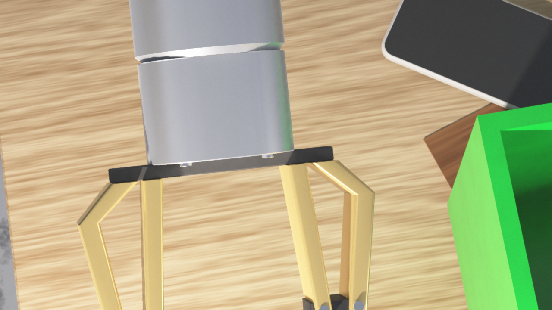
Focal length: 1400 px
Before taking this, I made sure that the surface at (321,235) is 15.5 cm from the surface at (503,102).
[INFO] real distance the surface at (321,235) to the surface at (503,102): 15.5 cm
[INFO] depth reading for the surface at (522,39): 96.7 cm
